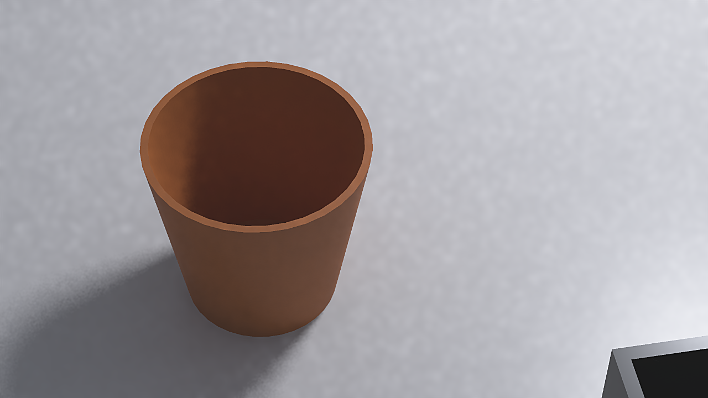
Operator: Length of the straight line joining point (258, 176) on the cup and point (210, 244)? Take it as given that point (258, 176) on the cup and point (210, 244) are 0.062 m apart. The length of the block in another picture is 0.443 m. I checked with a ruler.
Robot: 0.062 m
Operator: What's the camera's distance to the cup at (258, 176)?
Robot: 0.542 m
